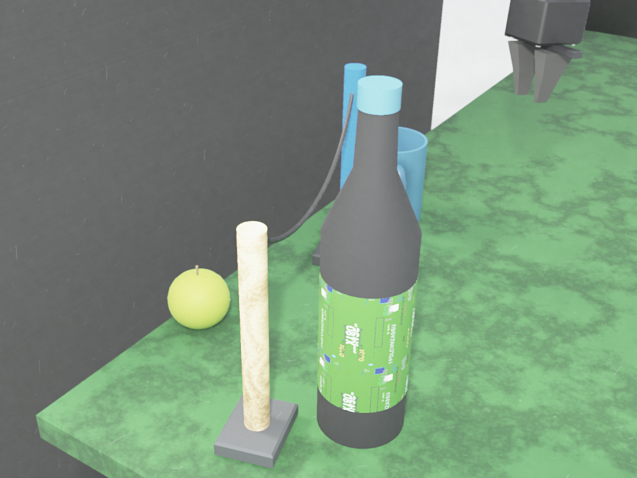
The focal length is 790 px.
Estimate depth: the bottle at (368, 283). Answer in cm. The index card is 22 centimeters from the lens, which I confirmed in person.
About 57 centimeters
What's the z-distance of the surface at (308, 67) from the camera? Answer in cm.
About 151.8 centimeters
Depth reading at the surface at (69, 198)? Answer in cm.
About 109.1 centimeters
